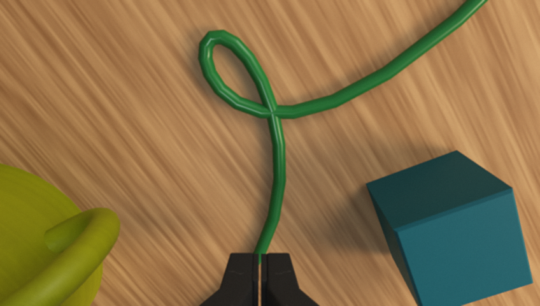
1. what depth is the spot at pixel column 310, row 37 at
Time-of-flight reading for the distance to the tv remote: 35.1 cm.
13.6 cm.
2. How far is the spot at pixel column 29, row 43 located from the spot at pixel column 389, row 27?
13.1 cm.
